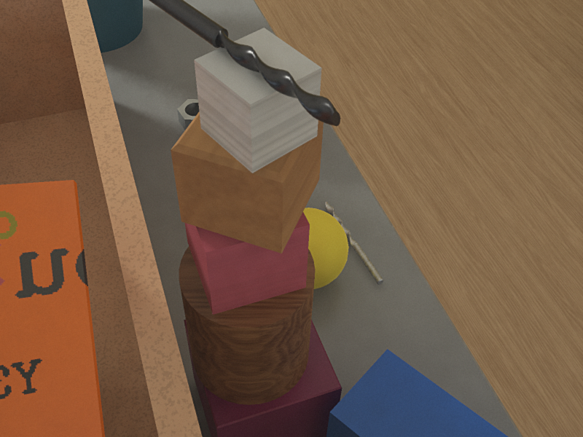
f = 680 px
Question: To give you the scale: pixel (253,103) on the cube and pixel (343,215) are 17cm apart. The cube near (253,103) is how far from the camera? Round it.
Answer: 11cm.

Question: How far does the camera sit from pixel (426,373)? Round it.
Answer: 23cm.

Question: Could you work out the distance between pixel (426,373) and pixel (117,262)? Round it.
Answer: 12cm.

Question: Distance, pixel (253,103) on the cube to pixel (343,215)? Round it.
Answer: 17cm.

